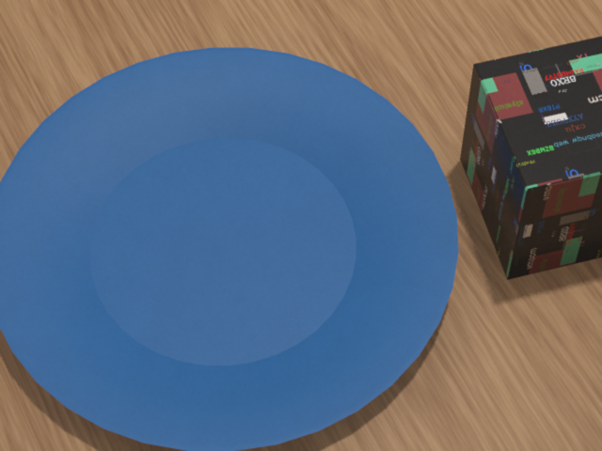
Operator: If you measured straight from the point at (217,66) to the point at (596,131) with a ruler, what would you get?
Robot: 19.6 centimetres or so.
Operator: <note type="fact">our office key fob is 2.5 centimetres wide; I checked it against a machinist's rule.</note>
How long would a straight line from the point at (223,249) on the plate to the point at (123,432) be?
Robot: 10.5 centimetres
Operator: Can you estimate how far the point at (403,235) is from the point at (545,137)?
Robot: I'd say 8.6 centimetres.
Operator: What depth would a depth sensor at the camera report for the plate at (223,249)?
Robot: Close to 67.8 centimetres.
